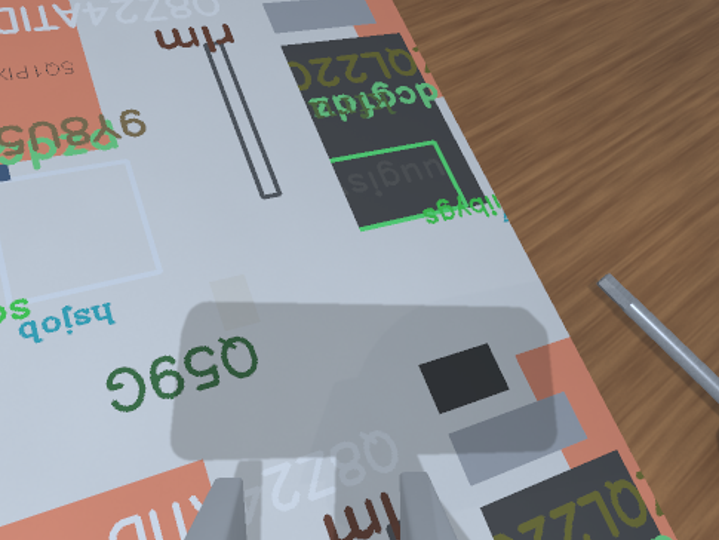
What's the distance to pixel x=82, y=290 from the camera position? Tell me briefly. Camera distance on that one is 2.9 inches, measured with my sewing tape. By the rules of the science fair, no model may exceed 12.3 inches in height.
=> 2.9 inches from the camera.
